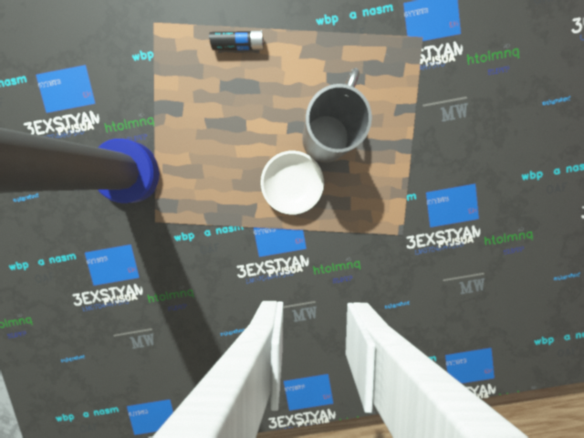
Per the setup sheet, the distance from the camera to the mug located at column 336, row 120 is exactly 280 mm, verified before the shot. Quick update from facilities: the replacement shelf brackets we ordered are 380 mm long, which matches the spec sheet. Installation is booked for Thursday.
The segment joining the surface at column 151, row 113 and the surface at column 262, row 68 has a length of 130 mm.
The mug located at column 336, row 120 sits 280 mm from the camera.
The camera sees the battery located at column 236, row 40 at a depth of 260 mm.
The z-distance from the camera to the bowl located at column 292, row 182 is 288 mm.
